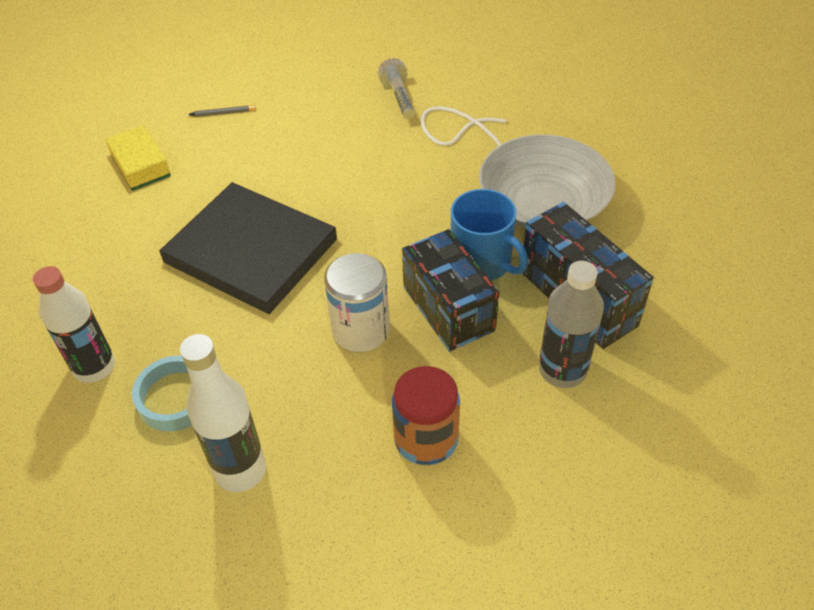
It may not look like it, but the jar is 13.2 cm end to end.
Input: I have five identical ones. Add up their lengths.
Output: 66 cm
